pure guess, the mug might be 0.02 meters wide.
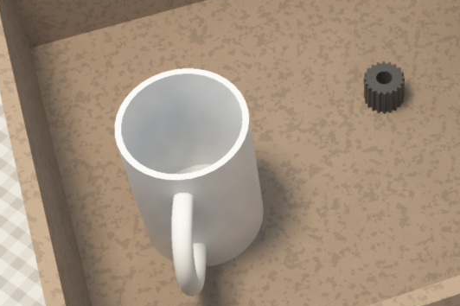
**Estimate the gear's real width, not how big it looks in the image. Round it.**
approx. 0.02 meters

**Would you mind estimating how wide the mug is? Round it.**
approx. 0.06 meters

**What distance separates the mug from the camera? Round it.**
approx. 0.64 meters

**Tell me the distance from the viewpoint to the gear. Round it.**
approx. 0.67 meters

